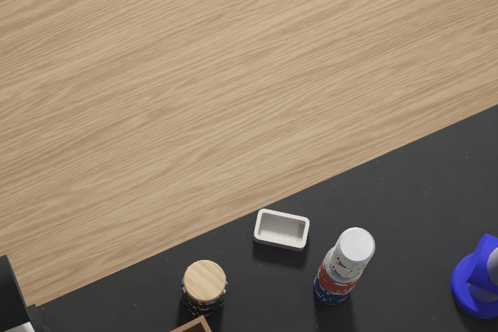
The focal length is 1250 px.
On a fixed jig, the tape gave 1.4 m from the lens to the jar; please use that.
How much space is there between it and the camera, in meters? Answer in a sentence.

That's given as 1.4 m.

